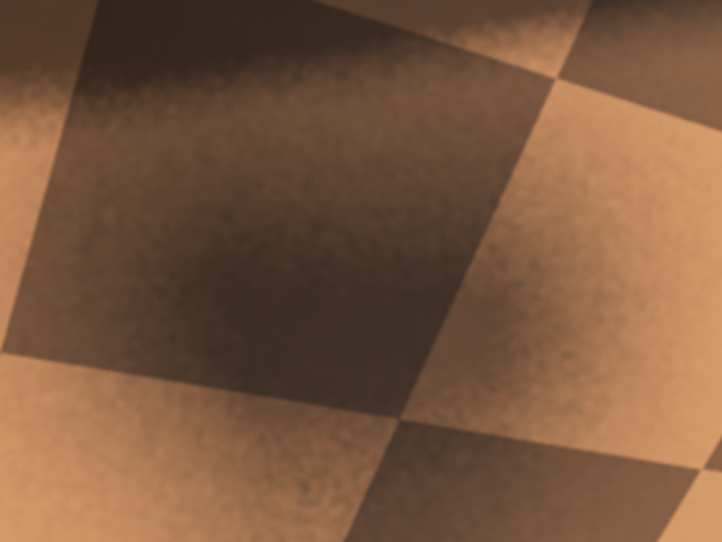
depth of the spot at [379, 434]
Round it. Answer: 13cm.
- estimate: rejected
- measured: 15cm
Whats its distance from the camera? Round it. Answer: 15cm.
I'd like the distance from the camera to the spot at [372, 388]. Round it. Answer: 15cm.
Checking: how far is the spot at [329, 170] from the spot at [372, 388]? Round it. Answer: 3cm.
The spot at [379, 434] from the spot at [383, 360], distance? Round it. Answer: 1cm.
